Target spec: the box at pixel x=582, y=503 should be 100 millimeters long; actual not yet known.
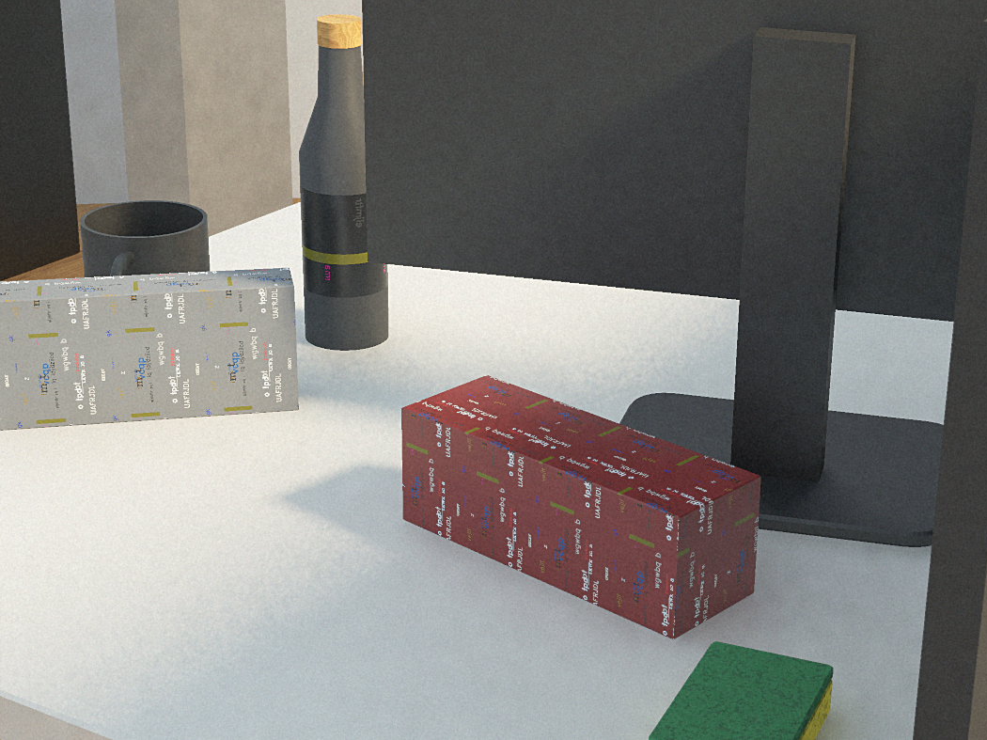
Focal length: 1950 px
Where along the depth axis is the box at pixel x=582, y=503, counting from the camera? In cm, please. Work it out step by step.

True size: about 21.9 cm
Endpoints: (401, 441), (755, 571)
Size in the image = sqrt((755 - 401)^2 + (571 - 441)^2) = 377 px
Distance = focal length * true size / size in the image = 1950 * 21.9 / 377 = 113.3 cm
